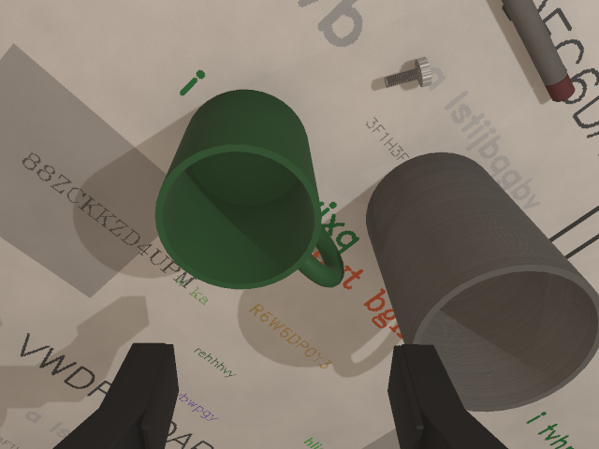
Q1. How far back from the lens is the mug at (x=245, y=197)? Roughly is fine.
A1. About 29 centimetres

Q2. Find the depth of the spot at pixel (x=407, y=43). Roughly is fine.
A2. About 26 centimetres

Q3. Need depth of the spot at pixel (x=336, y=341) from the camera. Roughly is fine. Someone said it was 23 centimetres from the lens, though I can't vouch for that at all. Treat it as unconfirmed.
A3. About 36 centimetres

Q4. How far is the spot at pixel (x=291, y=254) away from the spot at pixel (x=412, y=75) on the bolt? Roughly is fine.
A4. About 11 centimetres

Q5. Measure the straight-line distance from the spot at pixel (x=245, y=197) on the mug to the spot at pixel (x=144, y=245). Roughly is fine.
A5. About 7 centimetres

